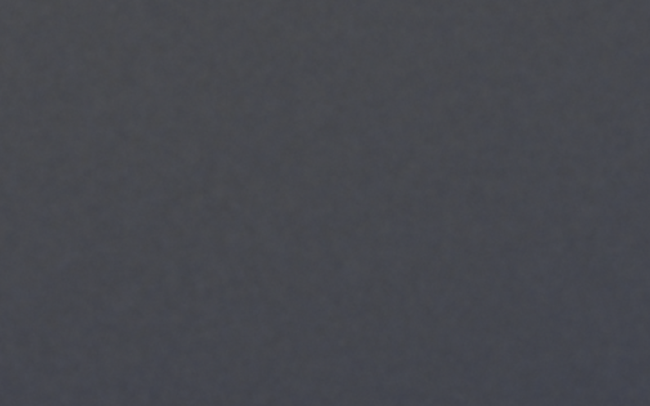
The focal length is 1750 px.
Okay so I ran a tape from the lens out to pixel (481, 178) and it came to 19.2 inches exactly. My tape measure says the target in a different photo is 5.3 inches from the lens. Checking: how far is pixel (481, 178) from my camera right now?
19.2 inches

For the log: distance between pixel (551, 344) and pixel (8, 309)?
Approx. 6.3 inches

